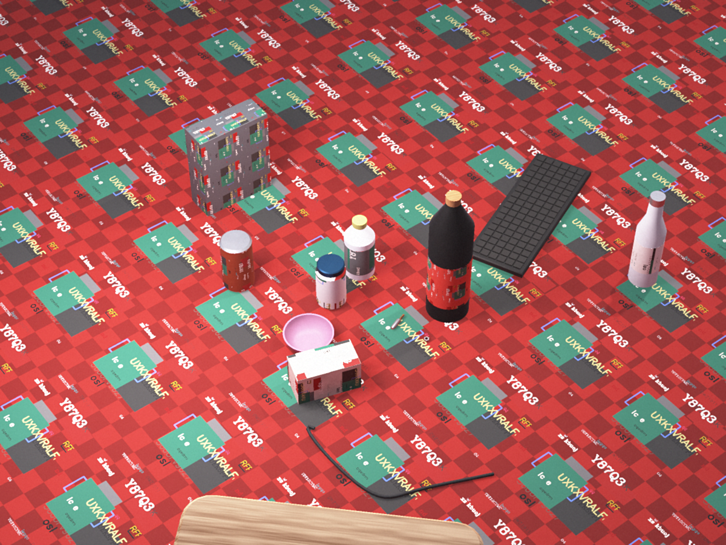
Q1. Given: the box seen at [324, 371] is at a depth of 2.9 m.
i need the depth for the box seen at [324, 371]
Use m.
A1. 2.9

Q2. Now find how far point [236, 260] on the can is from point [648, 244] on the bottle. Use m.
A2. 0.8

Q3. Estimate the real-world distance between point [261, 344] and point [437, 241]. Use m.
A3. 0.4

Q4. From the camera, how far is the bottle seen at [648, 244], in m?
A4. 3.1

